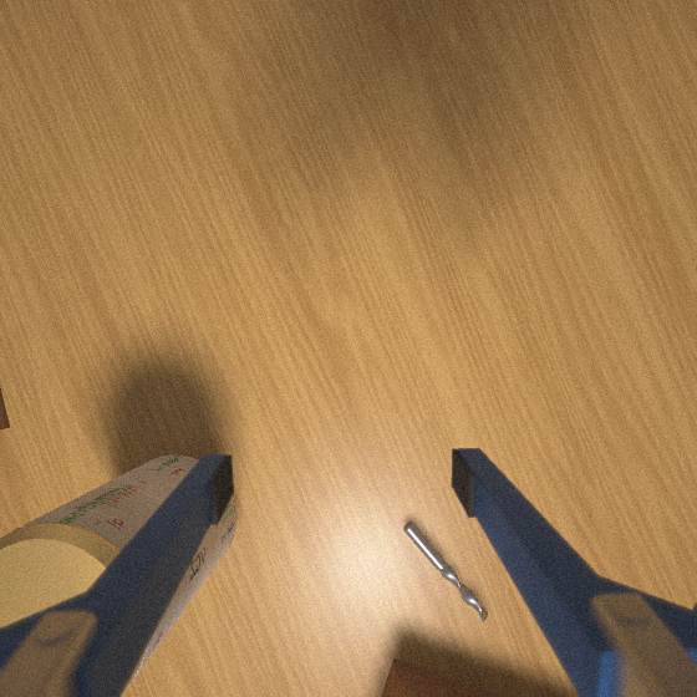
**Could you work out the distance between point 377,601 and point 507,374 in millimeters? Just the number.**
155

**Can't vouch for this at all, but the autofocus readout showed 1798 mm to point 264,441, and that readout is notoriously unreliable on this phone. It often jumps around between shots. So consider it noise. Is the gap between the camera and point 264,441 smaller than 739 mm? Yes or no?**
Yes

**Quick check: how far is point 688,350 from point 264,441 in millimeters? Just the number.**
249

